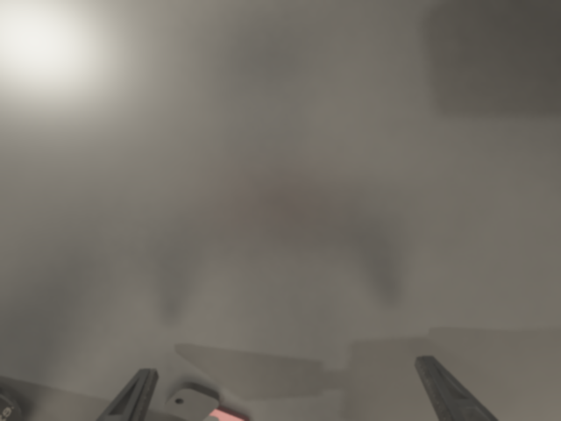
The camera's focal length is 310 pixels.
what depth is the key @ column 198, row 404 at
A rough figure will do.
0.14 meters

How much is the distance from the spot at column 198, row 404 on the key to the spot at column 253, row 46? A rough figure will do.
0.14 meters

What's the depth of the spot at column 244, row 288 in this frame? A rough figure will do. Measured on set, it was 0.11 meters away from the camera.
0.11 meters

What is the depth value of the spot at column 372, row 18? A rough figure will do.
0.07 meters

